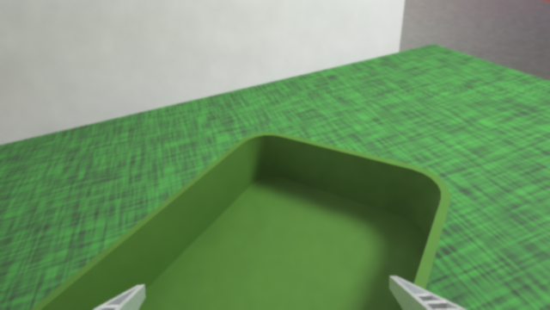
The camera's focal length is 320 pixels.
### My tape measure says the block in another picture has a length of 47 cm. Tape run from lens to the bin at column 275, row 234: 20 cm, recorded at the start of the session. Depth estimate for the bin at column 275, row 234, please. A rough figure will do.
20 cm

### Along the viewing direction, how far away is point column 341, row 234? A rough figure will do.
19 cm

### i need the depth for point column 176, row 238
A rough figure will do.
19 cm

